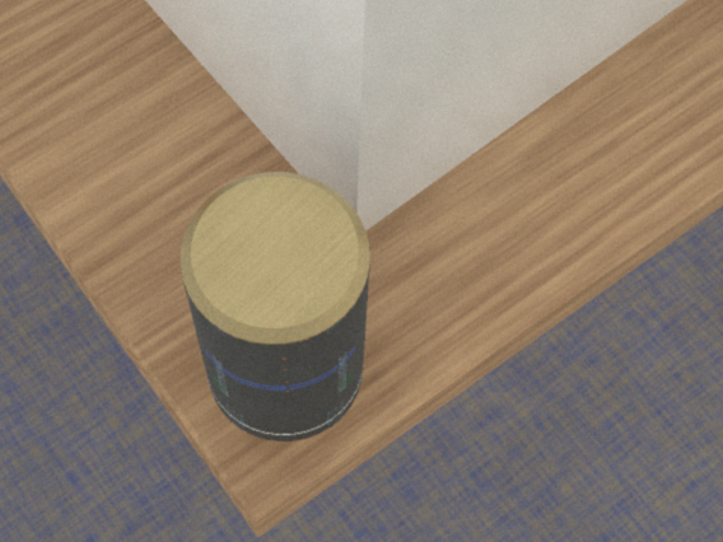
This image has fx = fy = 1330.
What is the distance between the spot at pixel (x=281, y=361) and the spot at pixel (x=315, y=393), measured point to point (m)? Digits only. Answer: 0.044
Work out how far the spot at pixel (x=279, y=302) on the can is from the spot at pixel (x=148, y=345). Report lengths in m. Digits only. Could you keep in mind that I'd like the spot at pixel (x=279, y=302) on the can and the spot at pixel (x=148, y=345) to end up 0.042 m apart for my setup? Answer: 0.14
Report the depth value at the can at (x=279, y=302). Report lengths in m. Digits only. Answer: 0.451
